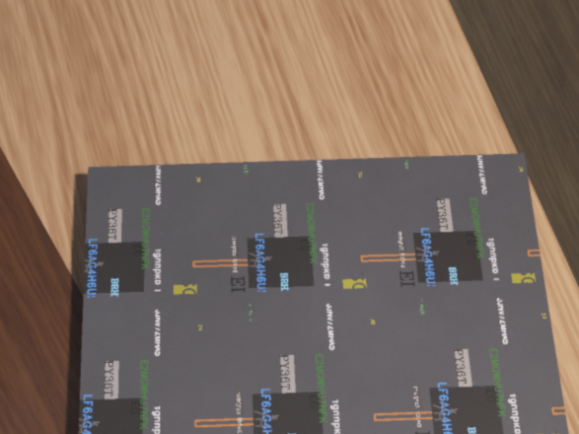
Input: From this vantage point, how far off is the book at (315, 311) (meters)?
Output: 0.532 m
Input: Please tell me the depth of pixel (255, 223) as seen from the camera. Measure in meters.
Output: 0.552 m
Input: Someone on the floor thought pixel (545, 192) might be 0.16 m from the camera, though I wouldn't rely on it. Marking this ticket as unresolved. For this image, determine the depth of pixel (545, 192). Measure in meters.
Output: 0.897 m
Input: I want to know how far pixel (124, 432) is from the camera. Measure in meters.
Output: 0.503 m
